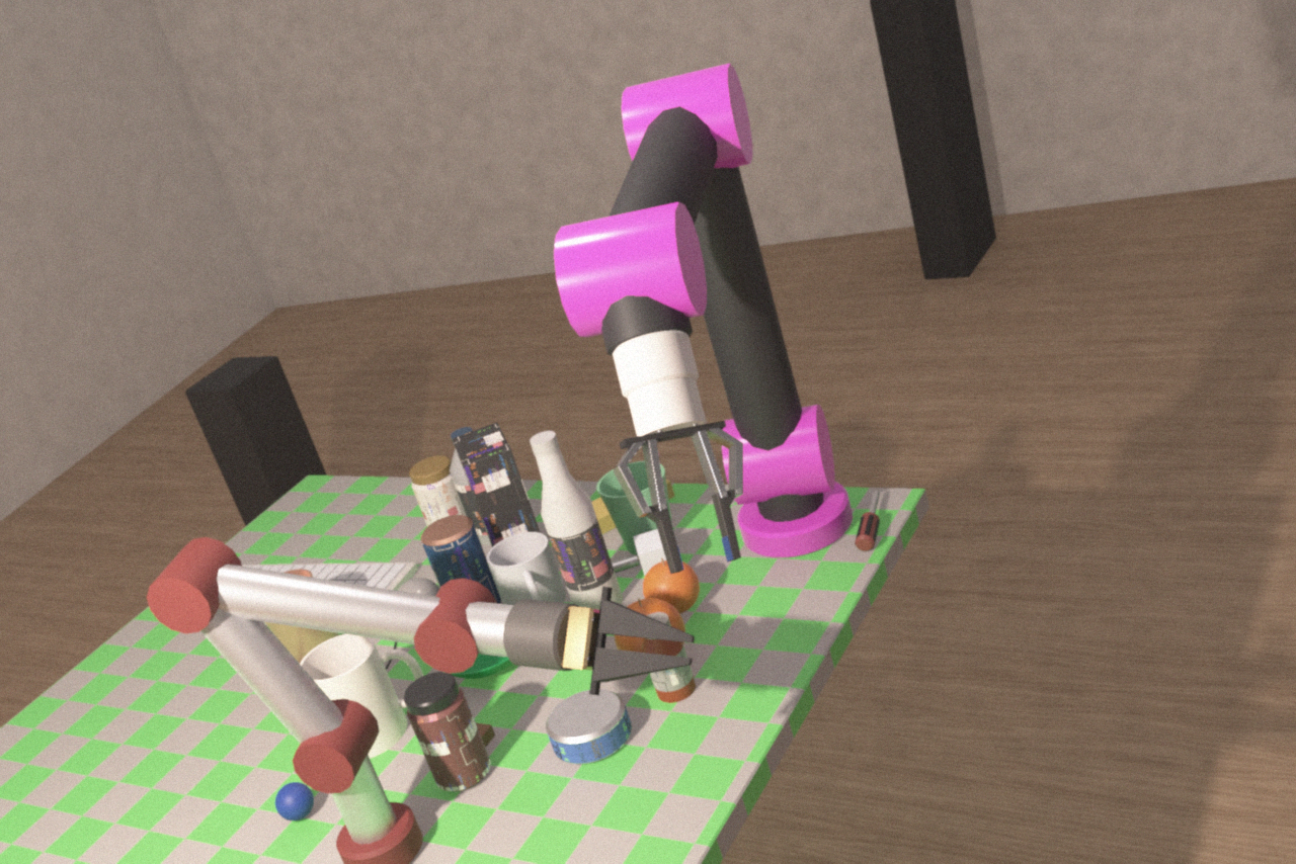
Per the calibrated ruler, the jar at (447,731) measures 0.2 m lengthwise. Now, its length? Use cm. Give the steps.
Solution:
Physical size ~ 20.0 cm (your figure)
Answer: 20.0 cm
